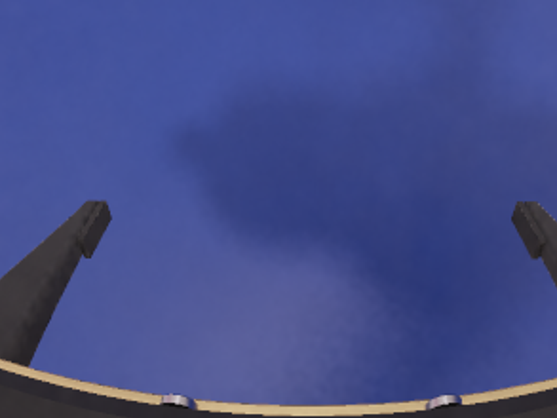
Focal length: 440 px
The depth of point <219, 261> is 16 cm.
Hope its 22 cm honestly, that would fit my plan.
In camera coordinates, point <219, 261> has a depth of 16 cm.
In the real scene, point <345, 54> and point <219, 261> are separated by 9 cm, point to point.
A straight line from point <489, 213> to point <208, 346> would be 11 cm long.
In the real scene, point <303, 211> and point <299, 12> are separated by 7 cm, point to point.
